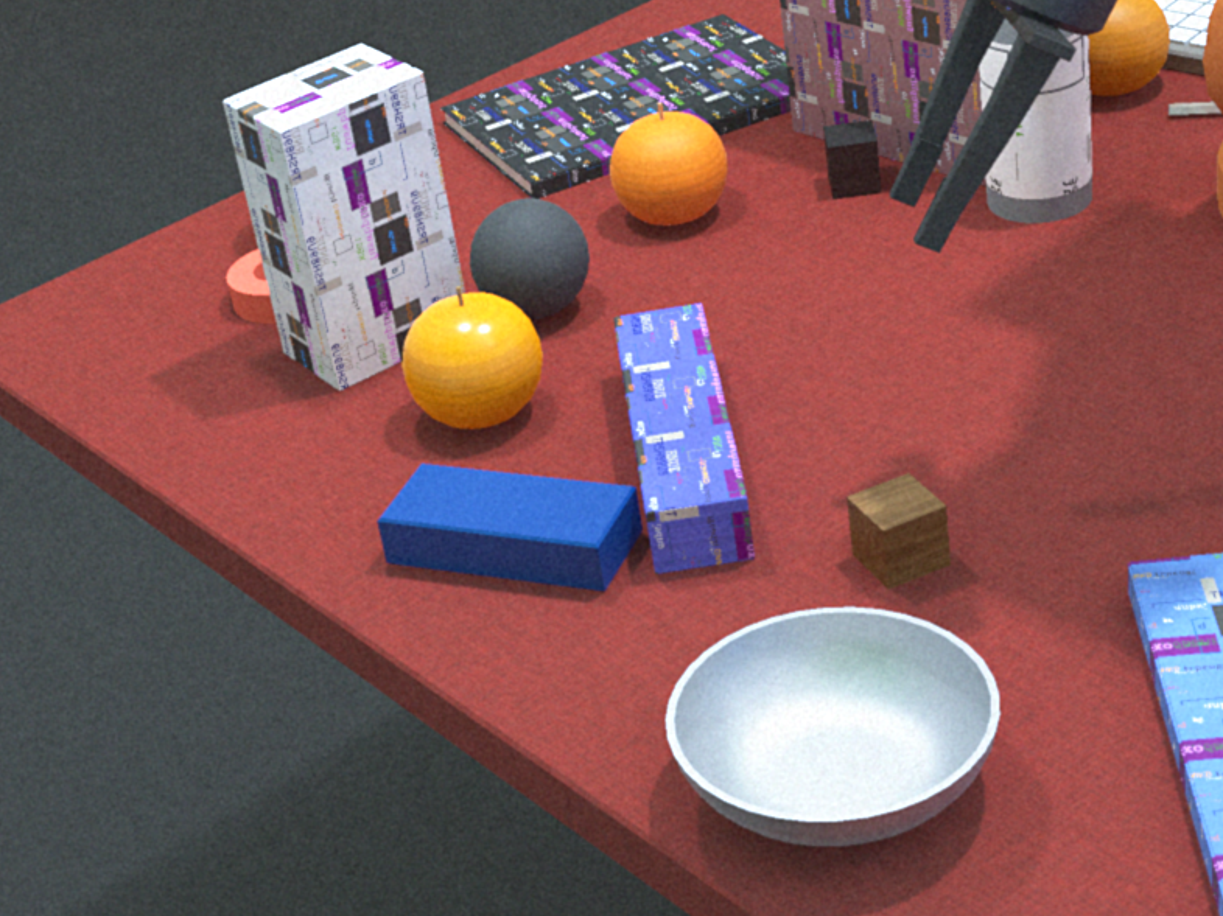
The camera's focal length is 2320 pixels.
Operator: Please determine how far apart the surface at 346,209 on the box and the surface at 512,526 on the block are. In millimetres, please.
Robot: 231 millimeters.
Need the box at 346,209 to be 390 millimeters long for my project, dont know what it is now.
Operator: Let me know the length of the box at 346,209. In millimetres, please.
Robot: 167 millimeters.
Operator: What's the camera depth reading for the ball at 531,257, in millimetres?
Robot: 1246 millimeters.
